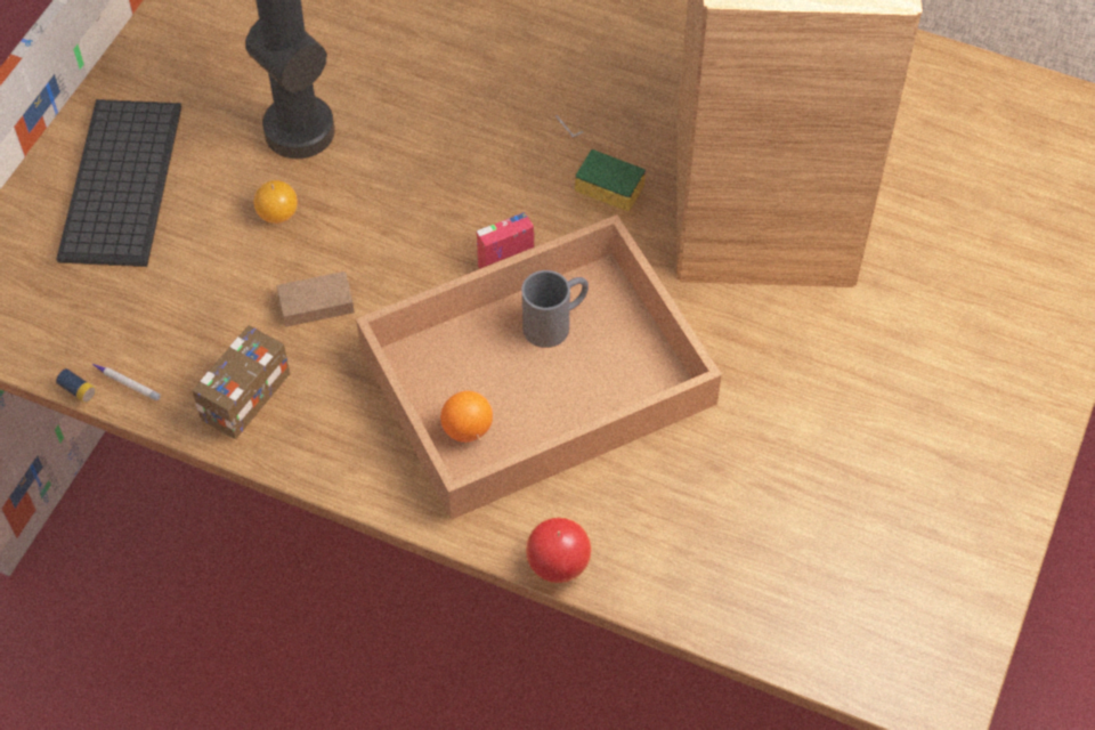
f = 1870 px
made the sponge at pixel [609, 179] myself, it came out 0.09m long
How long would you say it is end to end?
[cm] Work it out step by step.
Actual span ≈ 9.0 cm, as given
There's nothing to calculate: the length is 9.0 cm.
